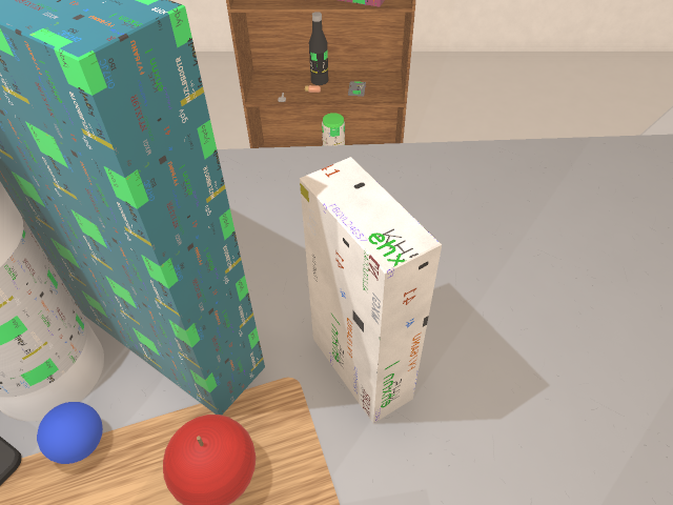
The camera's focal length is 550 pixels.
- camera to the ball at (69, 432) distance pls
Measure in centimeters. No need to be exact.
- ~38 cm.
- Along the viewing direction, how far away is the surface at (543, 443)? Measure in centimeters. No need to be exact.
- ~41 cm.
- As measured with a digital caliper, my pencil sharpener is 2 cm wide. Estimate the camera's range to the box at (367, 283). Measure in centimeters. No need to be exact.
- ~31 cm.
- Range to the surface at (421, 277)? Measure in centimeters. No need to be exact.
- ~31 cm.
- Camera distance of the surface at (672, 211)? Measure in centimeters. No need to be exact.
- ~57 cm.
